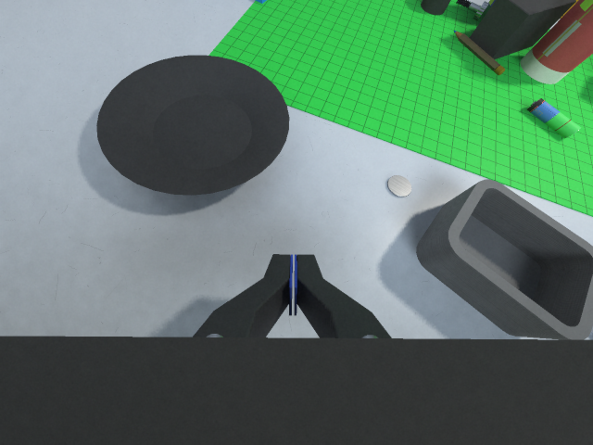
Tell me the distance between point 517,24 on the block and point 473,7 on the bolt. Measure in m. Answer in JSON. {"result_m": 0.1}
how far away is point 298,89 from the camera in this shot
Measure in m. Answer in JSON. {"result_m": 0.241}
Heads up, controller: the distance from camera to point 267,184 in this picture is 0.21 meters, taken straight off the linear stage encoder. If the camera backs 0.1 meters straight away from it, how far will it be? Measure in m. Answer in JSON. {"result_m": 0.31}
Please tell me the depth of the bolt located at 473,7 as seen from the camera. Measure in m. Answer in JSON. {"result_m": 0.347}
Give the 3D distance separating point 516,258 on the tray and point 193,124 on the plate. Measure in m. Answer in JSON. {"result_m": 0.317}
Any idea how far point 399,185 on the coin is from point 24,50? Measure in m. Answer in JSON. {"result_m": 0.403}
